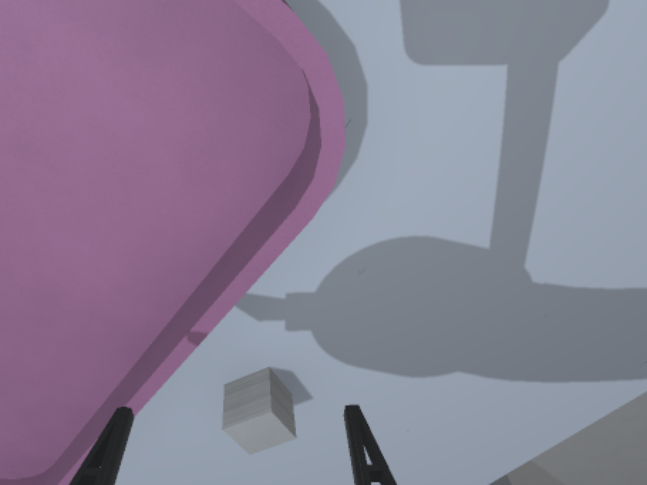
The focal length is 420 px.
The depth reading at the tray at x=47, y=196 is 15cm.
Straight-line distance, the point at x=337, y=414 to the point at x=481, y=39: 20cm.
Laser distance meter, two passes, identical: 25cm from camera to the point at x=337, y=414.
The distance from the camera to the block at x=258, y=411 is 20cm.
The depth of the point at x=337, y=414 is 25cm.
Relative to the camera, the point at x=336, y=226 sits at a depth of 18cm.
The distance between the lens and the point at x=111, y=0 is 12cm.
